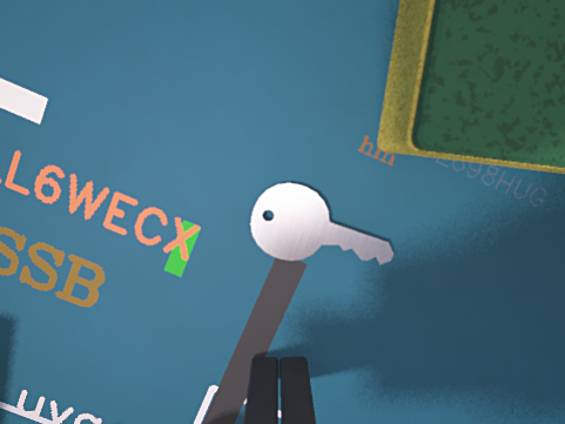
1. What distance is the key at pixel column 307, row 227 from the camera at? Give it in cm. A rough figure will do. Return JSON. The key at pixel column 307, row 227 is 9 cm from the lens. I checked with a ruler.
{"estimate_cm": 9}
